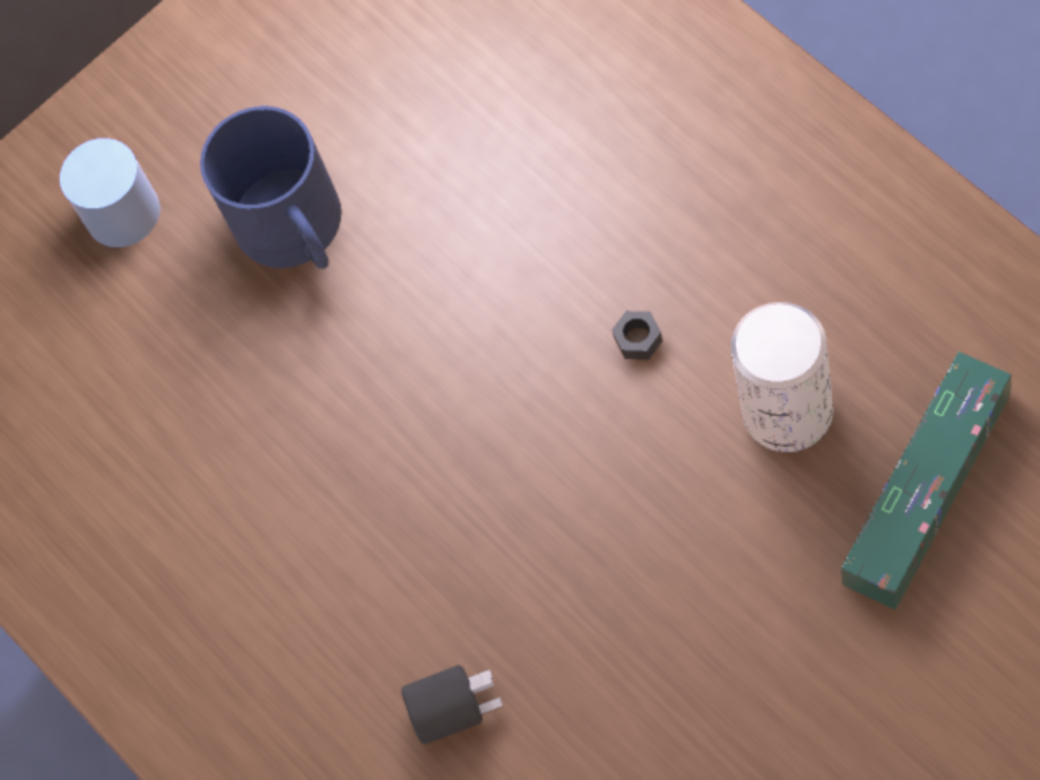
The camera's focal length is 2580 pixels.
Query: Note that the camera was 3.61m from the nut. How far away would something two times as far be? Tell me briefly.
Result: That comes to 7.22m.
